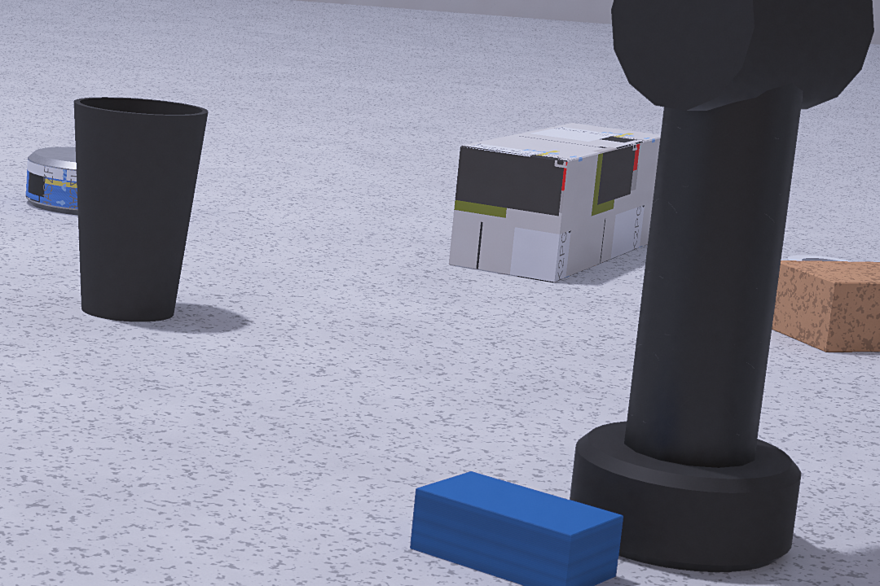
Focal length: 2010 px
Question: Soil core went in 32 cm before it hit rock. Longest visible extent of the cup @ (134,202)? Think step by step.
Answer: Distance ≈ 104.7 cm
Edge pixels: (128, 320), (141, 98)
Span in the image = sqrt((141 - 128)^2 + (320 - 98)^2) = 222 px
Real span = distance * span in the image / focal length = 104.7 * 222 / 2010 = 11.6 cm
